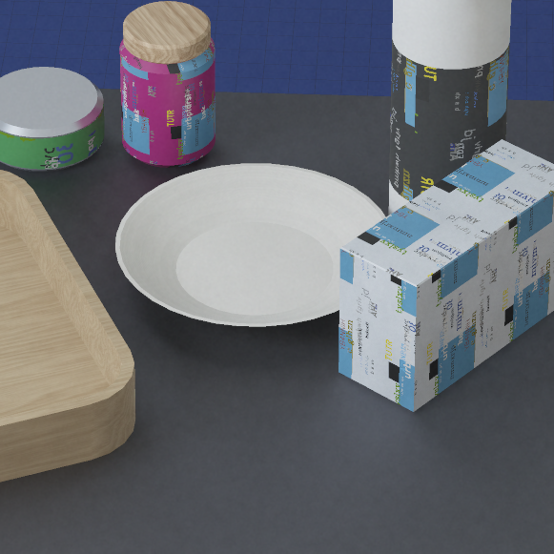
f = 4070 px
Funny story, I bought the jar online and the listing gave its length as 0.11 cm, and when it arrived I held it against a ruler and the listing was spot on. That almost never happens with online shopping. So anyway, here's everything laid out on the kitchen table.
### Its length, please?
It looks closer to 0.11 metres, so I'd double-check that 0.11 cm.

